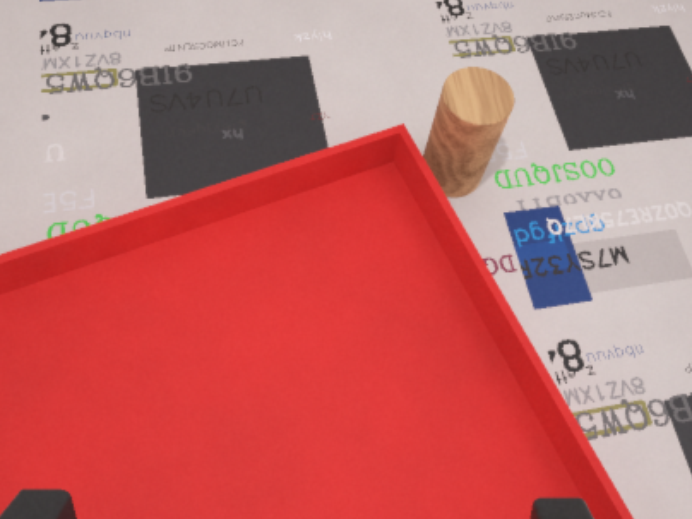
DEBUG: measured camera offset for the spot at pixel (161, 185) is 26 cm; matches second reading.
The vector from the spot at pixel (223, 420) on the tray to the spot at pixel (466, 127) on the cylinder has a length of 13 cm.
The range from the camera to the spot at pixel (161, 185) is 26 cm.
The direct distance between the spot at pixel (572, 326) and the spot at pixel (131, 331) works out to 16 cm.
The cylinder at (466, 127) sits 23 cm from the camera.
